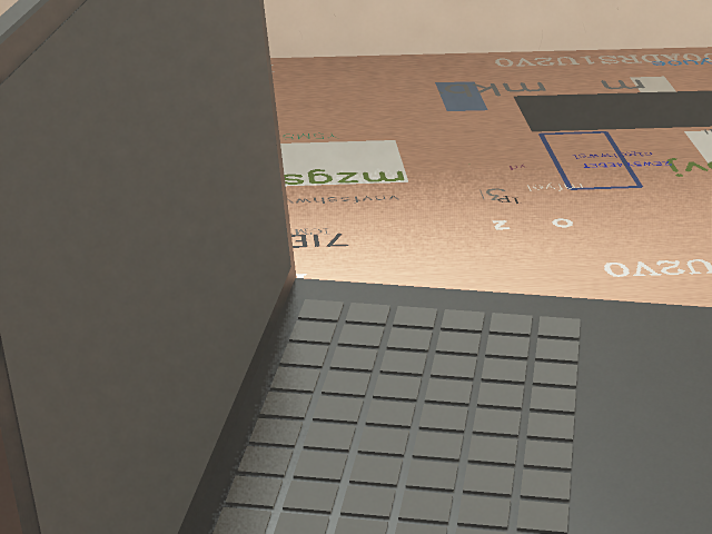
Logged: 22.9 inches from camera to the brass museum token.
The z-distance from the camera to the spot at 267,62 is 25.8 inches.
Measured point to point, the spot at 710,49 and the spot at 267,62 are 17.3 inches apart.
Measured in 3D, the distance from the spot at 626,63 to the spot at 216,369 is 19.5 inches.
